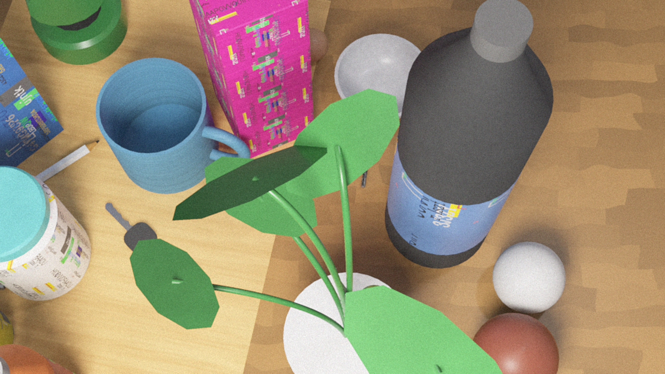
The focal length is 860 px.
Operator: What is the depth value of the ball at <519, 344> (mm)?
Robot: 626 mm
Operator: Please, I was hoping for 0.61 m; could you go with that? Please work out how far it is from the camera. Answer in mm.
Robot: 626 mm
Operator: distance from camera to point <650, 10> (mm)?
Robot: 805 mm
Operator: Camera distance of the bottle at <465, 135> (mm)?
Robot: 489 mm
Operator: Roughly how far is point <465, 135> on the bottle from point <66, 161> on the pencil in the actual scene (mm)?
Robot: 396 mm
